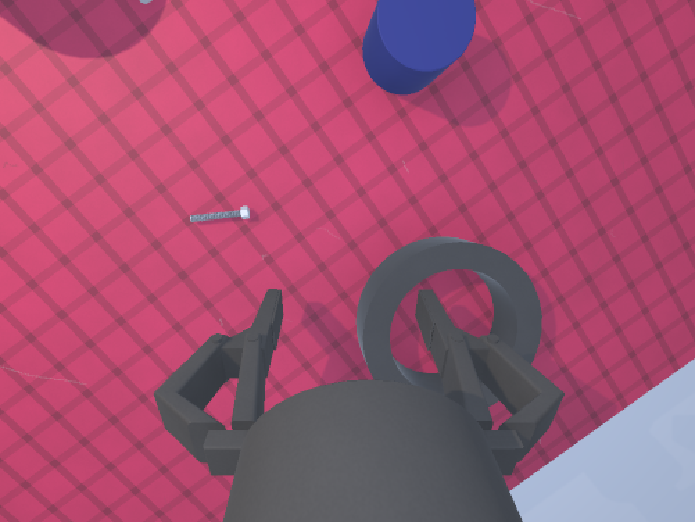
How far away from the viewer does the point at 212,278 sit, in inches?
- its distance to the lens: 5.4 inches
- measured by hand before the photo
5.4 inches
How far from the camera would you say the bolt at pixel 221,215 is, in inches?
5.1 inches
